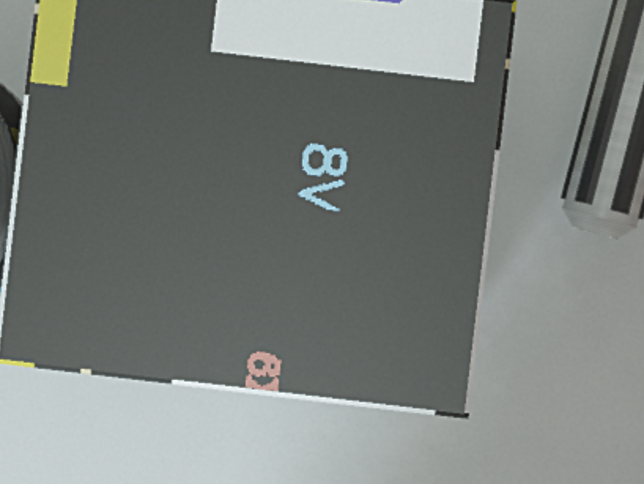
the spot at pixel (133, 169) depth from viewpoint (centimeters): 47.4
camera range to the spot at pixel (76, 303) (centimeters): 47.4
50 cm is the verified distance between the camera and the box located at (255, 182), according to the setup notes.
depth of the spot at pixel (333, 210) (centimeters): 50
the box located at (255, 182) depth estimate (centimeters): 50
